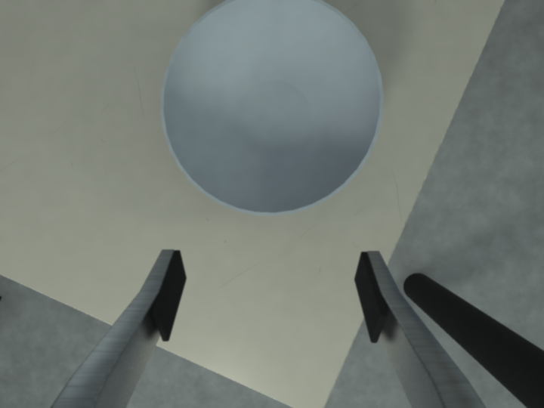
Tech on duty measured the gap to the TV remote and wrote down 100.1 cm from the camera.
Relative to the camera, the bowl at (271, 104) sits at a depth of 32 cm.
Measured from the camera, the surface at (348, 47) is 27.9 cm away.
